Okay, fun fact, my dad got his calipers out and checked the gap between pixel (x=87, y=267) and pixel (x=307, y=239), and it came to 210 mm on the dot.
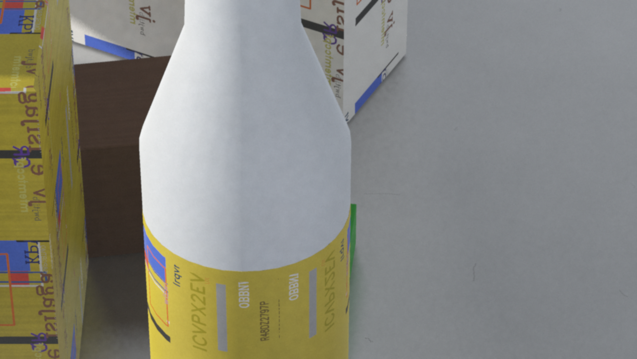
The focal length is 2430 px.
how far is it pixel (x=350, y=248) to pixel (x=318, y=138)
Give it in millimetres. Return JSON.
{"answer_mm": 196}
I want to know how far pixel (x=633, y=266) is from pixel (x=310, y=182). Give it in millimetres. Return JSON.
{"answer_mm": 247}
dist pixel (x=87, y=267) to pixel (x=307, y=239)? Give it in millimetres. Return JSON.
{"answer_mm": 210}
